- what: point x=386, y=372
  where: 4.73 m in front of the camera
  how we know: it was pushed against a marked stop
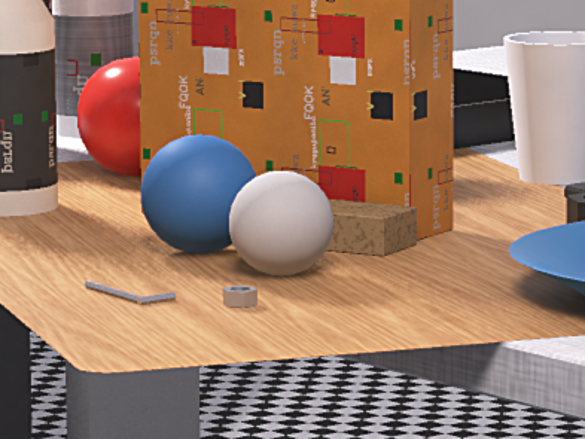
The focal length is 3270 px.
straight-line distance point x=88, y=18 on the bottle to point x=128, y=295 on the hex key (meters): 0.61
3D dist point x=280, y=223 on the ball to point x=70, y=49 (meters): 0.58
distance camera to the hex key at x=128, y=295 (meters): 1.83
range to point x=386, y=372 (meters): 4.73
